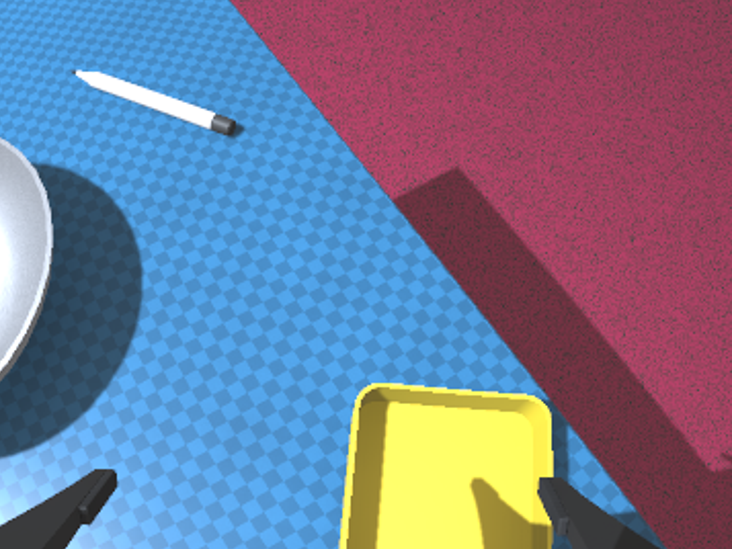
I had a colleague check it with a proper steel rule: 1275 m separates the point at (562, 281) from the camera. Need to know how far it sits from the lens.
Roughly 1275 mm. The 1275 m figure must have the wrong number or unit.
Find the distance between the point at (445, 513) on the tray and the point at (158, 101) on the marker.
307 mm.
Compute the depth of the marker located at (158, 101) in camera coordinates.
401 mm.
